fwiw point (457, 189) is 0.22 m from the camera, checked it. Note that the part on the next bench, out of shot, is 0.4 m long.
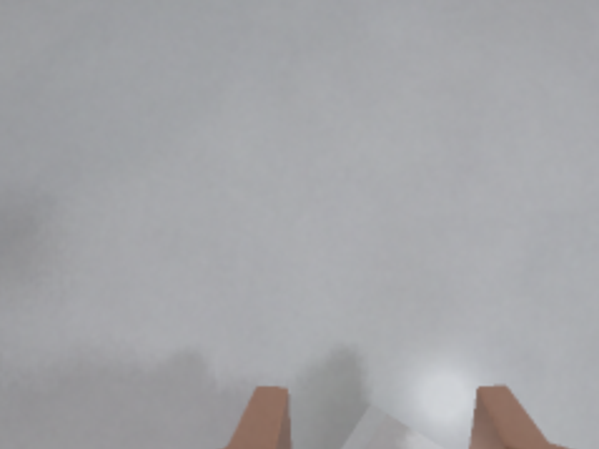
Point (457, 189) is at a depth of 0.22 m.
